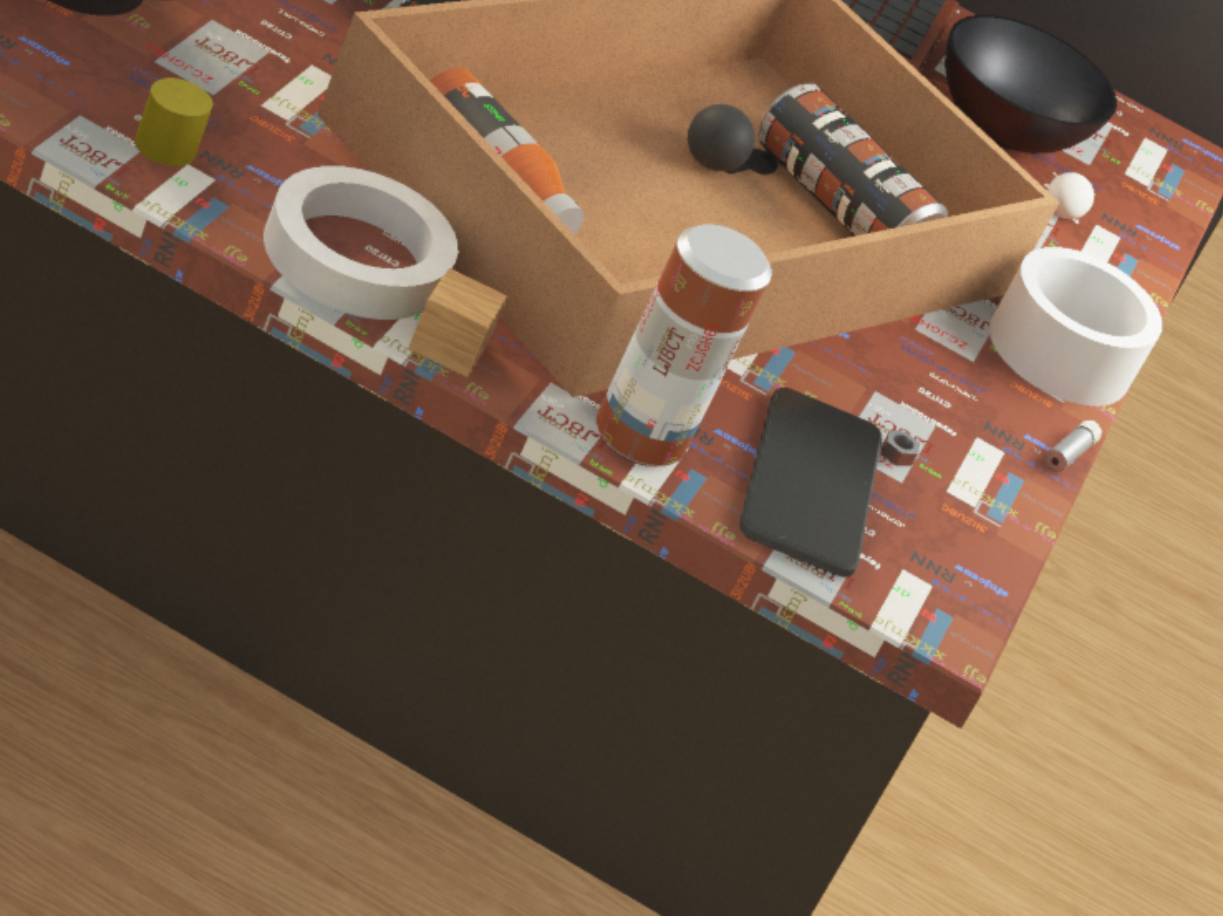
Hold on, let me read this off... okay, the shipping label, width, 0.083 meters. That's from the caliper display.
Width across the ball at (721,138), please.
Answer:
Approx. 0.04 meters.
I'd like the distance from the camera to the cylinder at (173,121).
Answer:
Approx. 1.63 meters.
